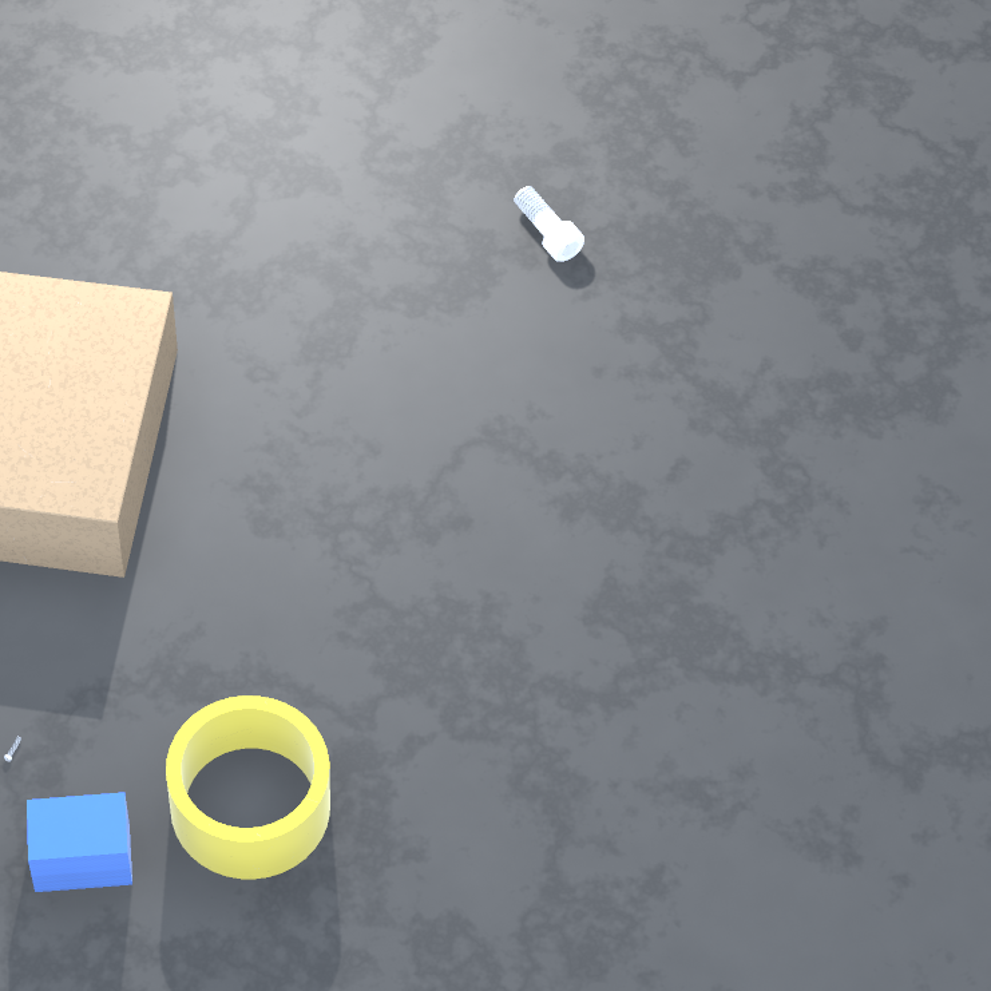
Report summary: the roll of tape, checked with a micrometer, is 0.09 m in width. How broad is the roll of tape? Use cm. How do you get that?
Real span ≈ 9.0 cm (given)
No estimate is needed, so the answer is 9.0 cm.
